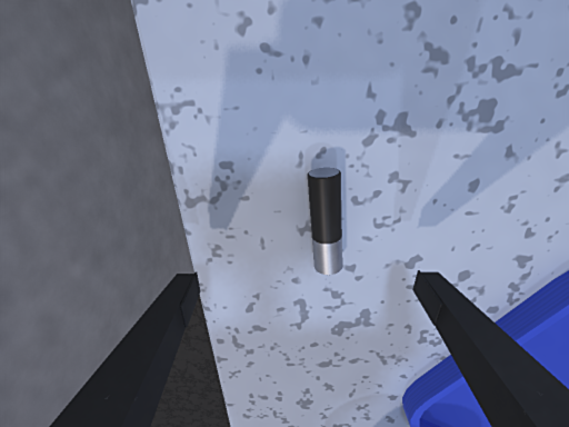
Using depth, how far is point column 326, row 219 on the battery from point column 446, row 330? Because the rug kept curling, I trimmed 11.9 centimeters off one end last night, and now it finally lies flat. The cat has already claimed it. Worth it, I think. 6 centimeters
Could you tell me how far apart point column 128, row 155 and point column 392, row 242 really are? 56.4 centimeters
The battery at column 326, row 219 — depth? 12.1 centimeters
